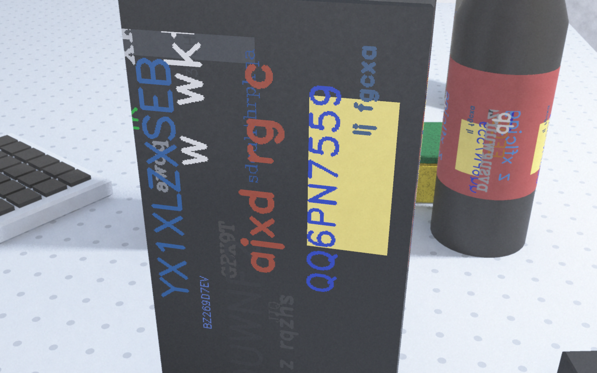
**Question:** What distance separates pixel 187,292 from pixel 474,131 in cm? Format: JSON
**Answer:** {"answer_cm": 20.1}

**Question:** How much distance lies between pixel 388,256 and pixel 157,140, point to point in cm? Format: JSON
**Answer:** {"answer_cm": 8.3}

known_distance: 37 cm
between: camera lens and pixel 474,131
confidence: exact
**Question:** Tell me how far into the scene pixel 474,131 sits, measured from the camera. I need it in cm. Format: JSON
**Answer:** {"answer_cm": 37}

